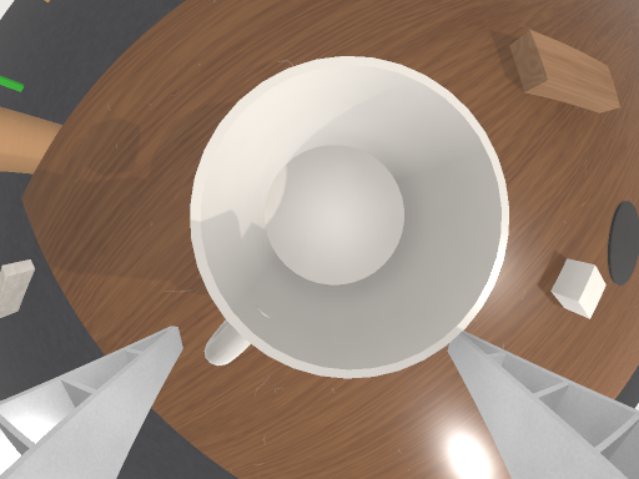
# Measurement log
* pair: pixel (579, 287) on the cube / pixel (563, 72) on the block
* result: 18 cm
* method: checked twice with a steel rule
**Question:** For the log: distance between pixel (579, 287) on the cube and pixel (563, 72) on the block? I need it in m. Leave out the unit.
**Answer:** 0.18

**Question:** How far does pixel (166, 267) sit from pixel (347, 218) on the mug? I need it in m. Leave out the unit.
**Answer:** 0.131

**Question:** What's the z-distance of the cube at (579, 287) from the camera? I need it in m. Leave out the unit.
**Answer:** 0.153

